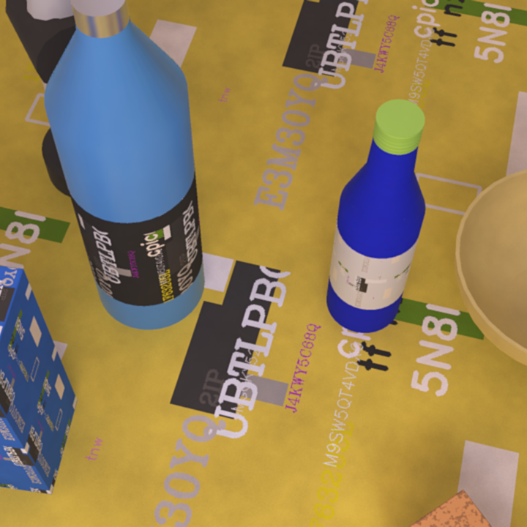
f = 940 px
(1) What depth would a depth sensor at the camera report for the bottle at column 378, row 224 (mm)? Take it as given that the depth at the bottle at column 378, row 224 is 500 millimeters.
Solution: It's 500 millimeters away.
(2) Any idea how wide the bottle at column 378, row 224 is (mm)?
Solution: 47 millimeters
